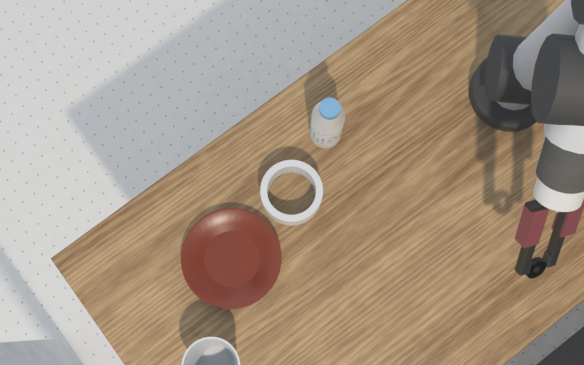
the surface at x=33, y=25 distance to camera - 2.12 m.
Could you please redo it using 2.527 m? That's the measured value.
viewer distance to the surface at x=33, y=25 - 2.527 m.
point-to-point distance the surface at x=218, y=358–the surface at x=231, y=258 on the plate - 0.185 m.
